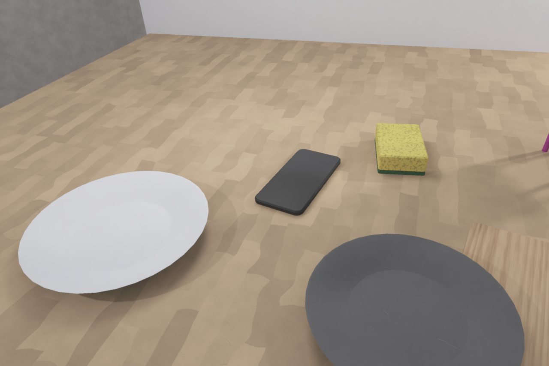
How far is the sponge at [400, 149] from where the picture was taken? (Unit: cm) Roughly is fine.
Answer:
60 centimetres
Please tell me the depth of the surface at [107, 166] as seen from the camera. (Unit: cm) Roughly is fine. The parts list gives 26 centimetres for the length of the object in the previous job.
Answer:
66 centimetres
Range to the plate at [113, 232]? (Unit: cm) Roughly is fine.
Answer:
52 centimetres
